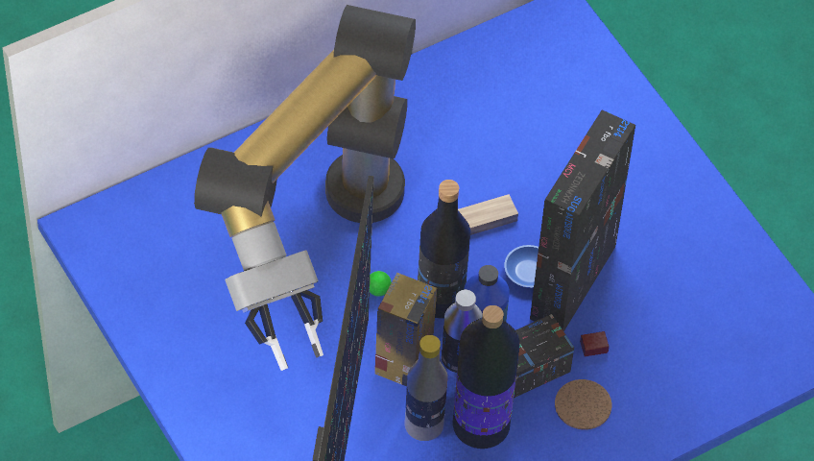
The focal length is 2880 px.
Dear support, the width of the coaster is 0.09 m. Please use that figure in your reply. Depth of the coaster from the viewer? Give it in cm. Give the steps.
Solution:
True span ≈ 9.0 cm, as given
Edge pixels: (555, 404), (610, 404)
Span in pixels = 610 − 555 = 55 px
Distance = focal length × true span / span in pixels = 2880 × 9.0 / 55 = 471.3 cm
